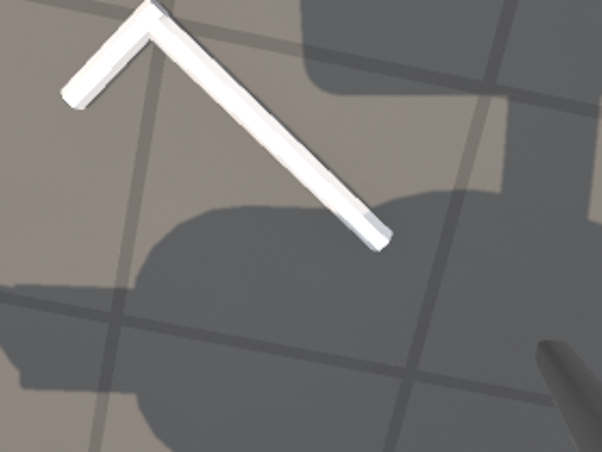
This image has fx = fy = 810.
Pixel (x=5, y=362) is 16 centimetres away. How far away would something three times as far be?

Going by the figure you gave, it's 48 centimetres.

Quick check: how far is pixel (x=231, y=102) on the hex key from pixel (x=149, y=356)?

It comes to 5.4 centimetres.

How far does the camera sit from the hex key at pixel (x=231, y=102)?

It's 13.7 centimetres away.

